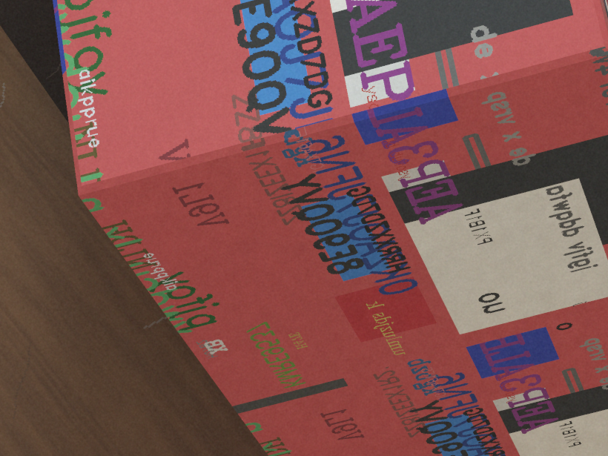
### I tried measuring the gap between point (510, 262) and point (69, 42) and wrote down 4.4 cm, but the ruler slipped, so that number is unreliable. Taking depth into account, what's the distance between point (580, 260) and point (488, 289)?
roughly 1.4 cm

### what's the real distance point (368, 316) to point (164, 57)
I'd say 5.9 cm.

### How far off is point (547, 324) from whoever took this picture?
Estimated at 39.4 cm.

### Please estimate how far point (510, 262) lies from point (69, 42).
Approximately 7.1 cm.

